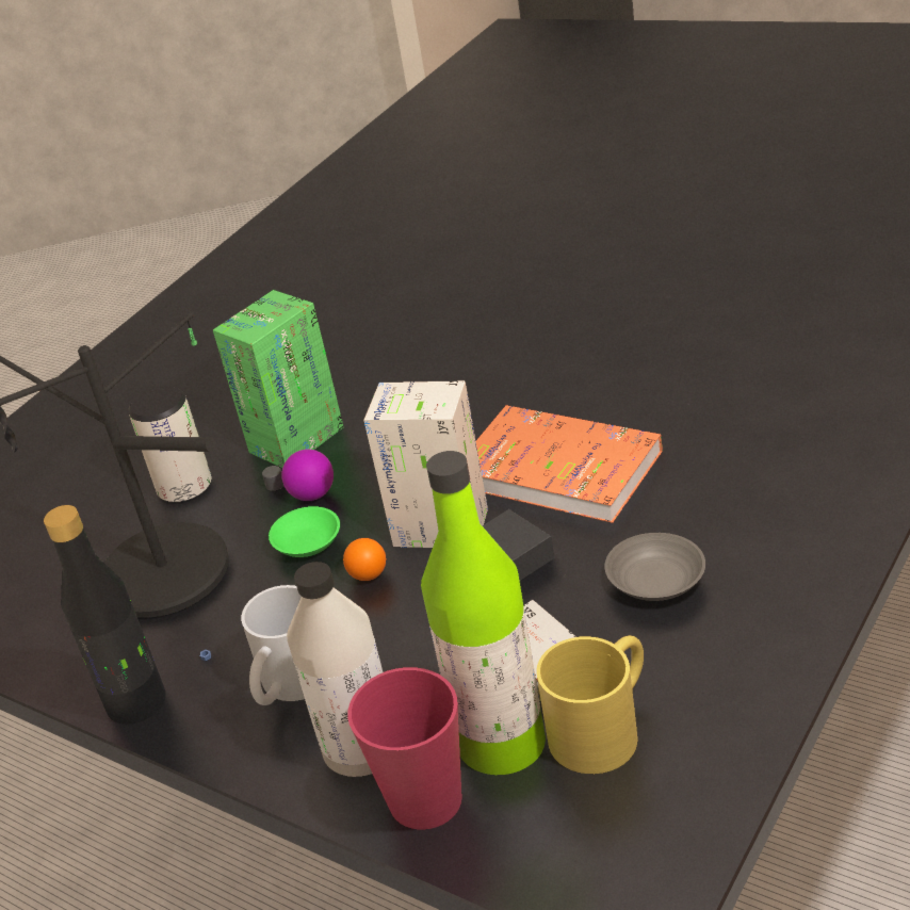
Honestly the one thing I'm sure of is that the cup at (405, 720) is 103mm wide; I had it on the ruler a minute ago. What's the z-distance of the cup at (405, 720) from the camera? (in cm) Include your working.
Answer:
Physical size = 10.3 cm (from the question)
Opposite edges: (370, 768), (457, 727)
Size in the image = sqrt((457 - 370)**2 + (768 - 727)**2) = 96 px
Focal length ~ 1370 px
Distance from the camera = focal length * physical size / size in the image = 1370 * 10.3 / 96 = 147.0 cm
